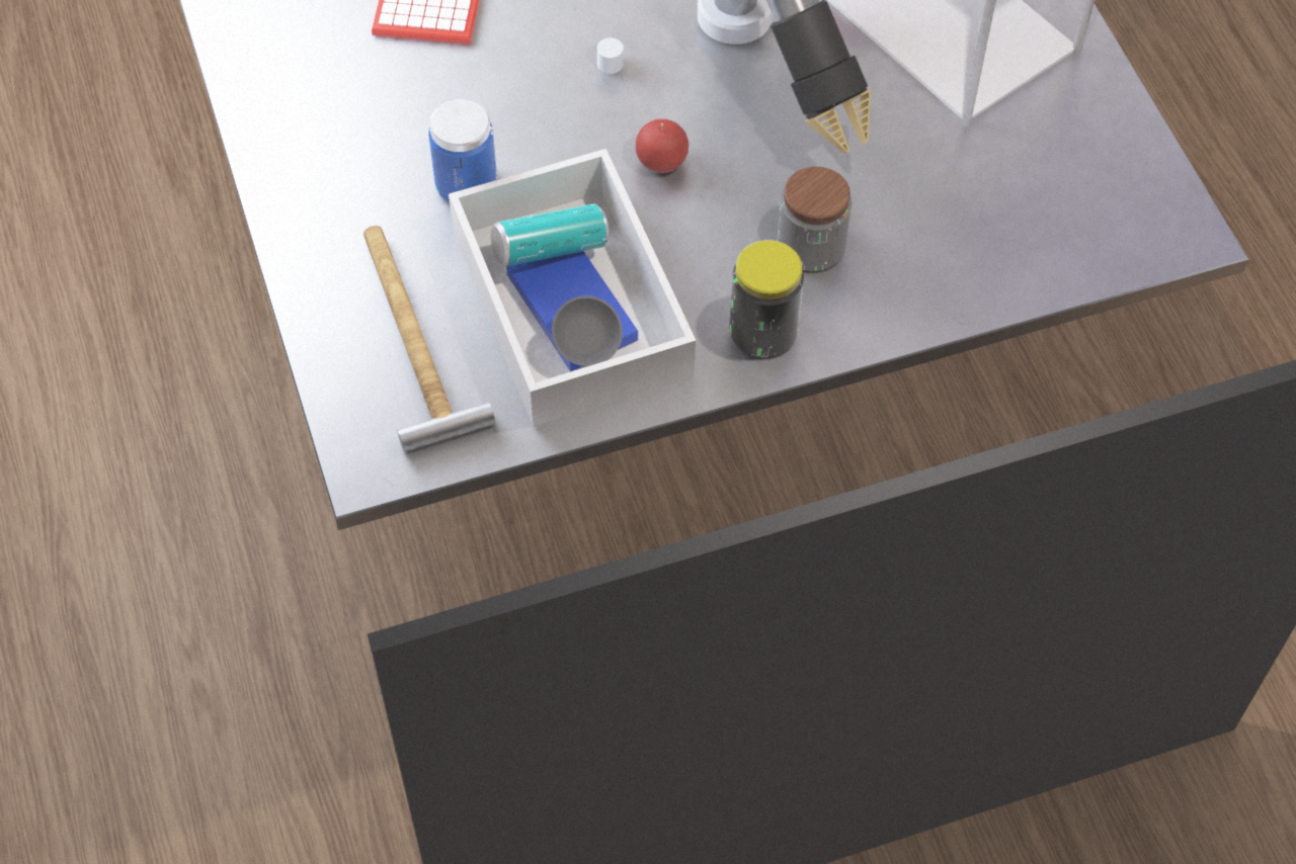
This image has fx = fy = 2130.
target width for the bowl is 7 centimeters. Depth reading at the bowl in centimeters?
249 centimeters
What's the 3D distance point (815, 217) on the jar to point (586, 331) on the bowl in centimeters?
30 centimeters
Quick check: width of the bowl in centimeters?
8 centimeters
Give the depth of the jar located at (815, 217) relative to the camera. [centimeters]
249 centimeters
